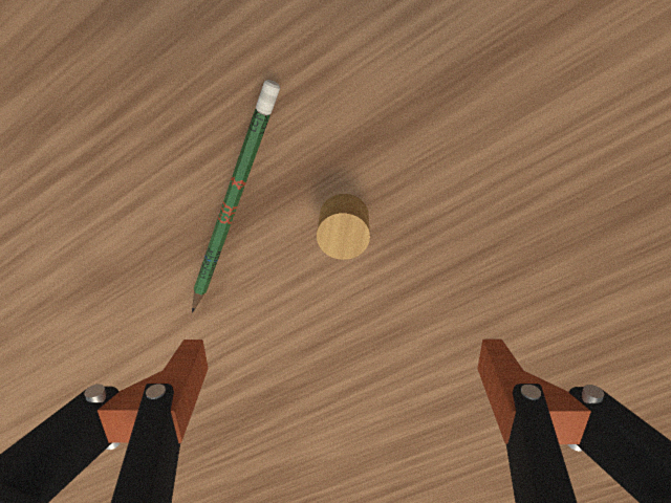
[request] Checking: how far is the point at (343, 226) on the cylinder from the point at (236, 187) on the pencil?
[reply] 2.2 inches
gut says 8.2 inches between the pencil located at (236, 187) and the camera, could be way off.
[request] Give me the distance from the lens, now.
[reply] 9 inches
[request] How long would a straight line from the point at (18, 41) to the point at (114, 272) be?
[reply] 4.8 inches
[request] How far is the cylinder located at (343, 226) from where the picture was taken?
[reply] 8.7 inches
